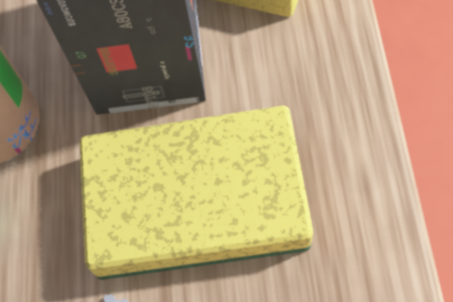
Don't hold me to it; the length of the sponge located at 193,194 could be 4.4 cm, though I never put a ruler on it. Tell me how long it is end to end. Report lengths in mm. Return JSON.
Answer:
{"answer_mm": 109}
